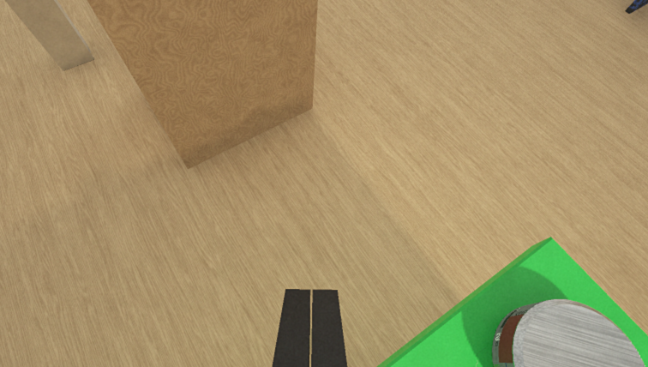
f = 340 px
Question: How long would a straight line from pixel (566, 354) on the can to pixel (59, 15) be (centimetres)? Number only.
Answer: 186.8

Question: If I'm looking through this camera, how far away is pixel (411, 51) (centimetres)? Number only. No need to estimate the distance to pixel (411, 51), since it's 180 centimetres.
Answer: 180

